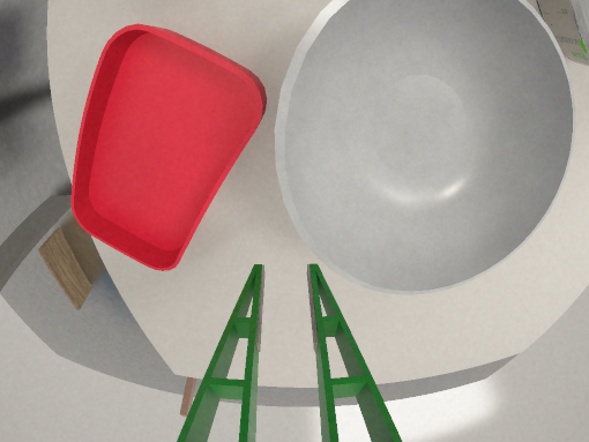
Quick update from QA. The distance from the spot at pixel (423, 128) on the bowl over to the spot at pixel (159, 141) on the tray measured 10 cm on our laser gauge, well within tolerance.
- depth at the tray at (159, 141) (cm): 8.5
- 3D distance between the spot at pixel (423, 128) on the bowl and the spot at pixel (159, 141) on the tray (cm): 10
